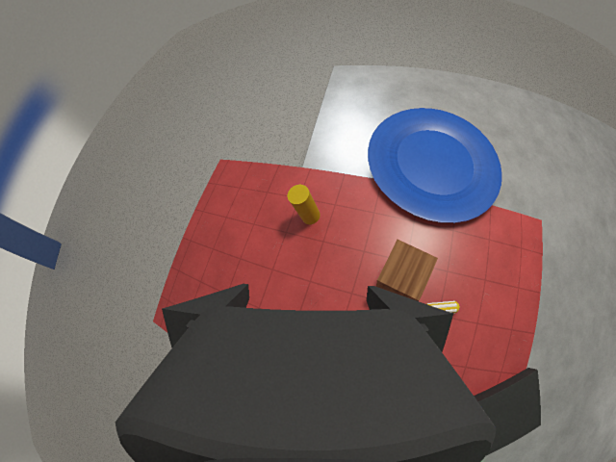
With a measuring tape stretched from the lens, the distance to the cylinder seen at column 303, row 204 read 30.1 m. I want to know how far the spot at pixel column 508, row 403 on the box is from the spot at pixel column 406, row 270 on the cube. 23.5 cm
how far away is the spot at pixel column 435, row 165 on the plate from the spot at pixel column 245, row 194 31.9 cm
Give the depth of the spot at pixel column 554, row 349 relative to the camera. 18.9 cm
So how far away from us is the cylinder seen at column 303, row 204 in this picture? It looks closer to 30.1 cm, so I'd double-check that 30.1 m.
